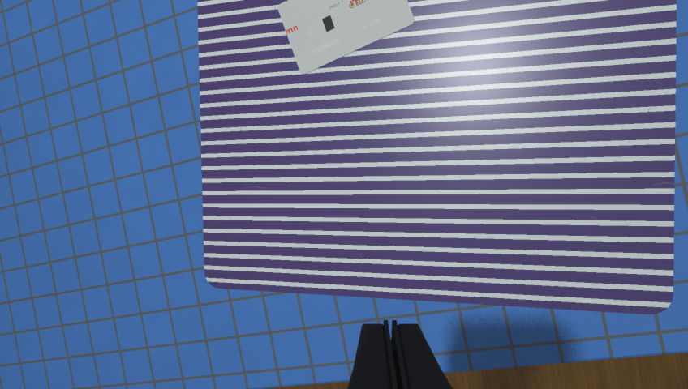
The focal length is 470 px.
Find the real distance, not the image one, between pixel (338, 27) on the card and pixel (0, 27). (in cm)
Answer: 31.2 cm
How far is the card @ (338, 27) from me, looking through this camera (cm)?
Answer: 32.5 cm
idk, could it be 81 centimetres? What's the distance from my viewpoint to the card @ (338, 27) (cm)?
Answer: 32.5 cm
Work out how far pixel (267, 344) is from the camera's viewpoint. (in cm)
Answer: 35.1 cm
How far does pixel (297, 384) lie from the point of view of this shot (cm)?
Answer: 34.6 cm
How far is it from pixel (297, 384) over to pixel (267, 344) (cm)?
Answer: 3.6 cm
